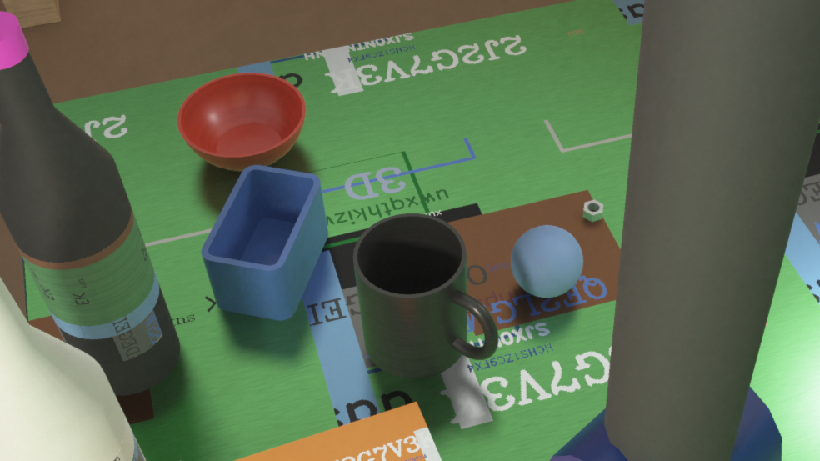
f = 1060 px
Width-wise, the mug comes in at 8.1 centimeters.
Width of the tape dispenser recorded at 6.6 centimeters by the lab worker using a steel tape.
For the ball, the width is 5.5 centimeters.
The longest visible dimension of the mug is 12.2 centimeters.
